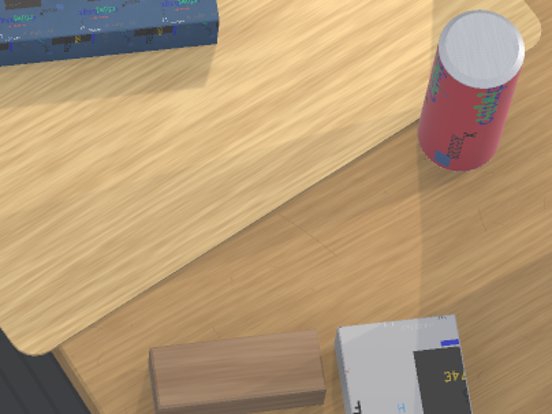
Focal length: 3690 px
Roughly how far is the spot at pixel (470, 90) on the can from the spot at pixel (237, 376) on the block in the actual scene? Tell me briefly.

Straight line: 0.7 ft.

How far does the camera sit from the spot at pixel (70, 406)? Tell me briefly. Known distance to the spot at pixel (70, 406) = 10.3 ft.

The camera is 10.3 ft from the spot at pixel (70, 406).

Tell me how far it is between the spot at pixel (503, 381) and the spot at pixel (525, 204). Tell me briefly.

Straight line: 0.4 ft.

